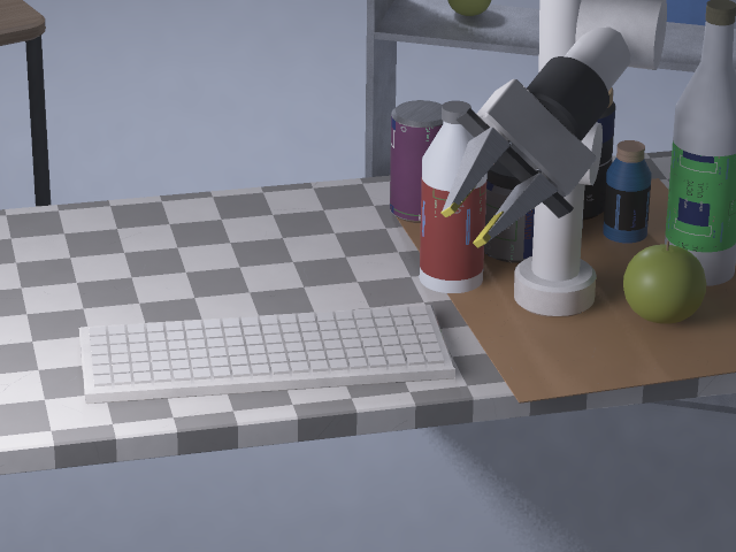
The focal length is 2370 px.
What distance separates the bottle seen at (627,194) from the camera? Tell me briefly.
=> 254 centimetres from the camera.
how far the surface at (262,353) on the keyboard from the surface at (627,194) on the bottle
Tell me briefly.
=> It's about 47 centimetres.
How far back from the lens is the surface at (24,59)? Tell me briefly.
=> I'd estimate 512 centimetres.
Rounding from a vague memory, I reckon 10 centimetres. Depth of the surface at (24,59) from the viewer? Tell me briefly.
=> 512 centimetres.
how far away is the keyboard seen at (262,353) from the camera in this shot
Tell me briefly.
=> Close to 232 centimetres.
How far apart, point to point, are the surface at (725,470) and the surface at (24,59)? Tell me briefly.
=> roughly 208 centimetres
